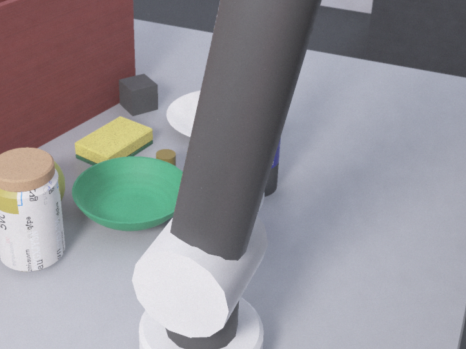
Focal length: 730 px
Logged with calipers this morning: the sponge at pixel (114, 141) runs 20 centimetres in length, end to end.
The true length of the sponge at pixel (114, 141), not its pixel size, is 20 centimetres.
